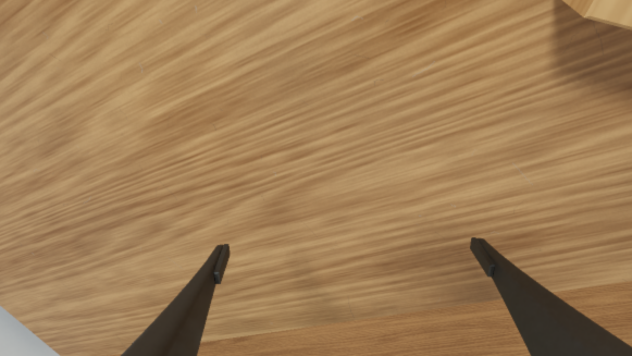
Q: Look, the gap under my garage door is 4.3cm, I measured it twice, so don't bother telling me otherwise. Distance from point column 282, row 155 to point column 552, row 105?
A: About 10.8cm
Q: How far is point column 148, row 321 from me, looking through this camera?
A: About 28.9cm
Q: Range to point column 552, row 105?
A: About 14.7cm
